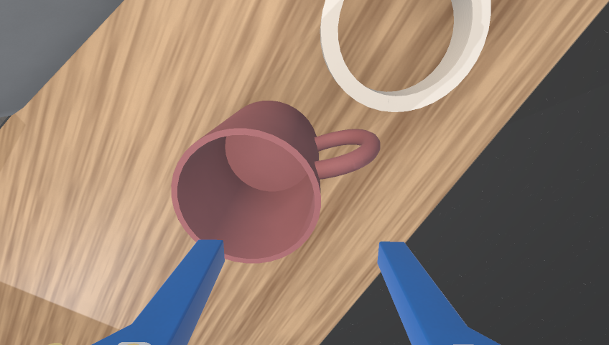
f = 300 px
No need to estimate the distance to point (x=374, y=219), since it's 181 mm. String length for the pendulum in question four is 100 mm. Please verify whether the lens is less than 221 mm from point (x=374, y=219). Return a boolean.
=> True
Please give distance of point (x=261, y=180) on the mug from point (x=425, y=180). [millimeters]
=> 94
